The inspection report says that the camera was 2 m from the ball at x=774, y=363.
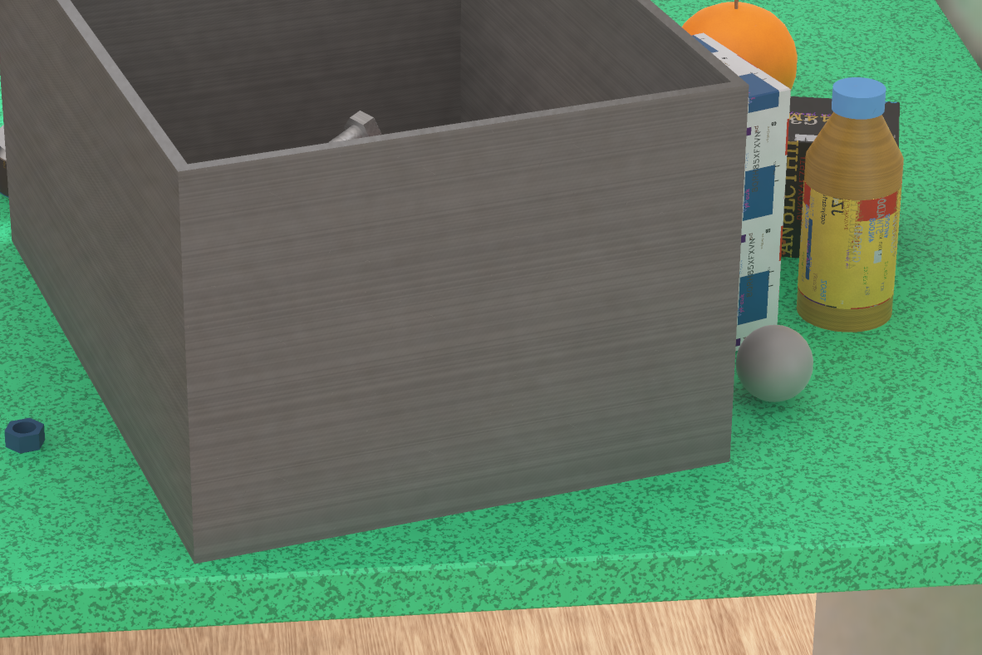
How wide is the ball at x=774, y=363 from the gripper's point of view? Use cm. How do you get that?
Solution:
Depth = 200.0 cm, as given
Endpoints: (736, 363), (812, 363)
Size in pixels = 812 - 736 = 76 px
Focal length ≈ 3110 px
Actual size = depth * size in pixels / focal length = 200.0 * 76 / 3110 = 4.9 cm
